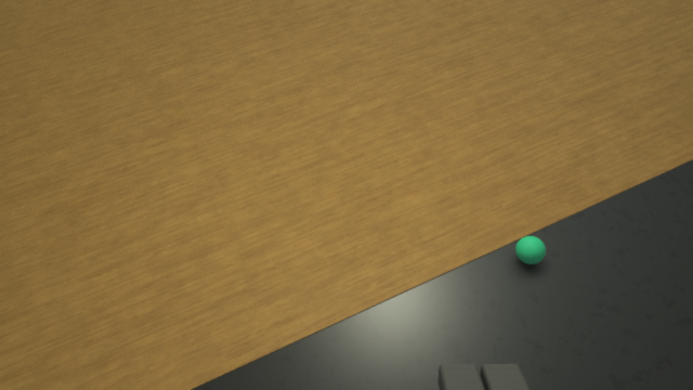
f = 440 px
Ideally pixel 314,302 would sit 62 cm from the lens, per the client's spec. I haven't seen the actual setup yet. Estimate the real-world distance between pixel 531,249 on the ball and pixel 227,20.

About 228.5 cm.

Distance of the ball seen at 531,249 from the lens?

About 46.1 cm.

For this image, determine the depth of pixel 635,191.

About 52.9 cm.

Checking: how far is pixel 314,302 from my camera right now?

About 128.4 cm.

